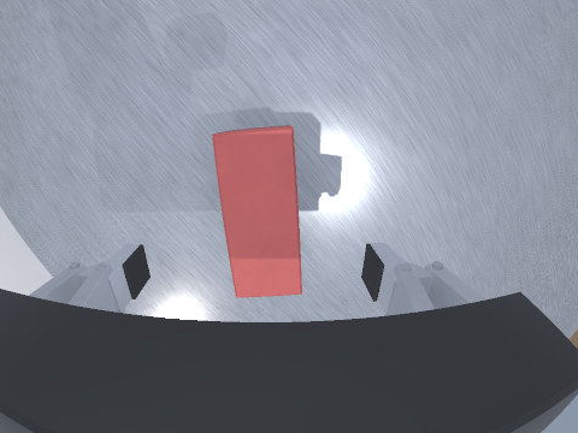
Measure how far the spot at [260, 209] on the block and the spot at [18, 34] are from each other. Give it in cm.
30.6cm
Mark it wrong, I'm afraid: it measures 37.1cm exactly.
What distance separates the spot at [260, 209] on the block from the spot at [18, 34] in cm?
37.1cm
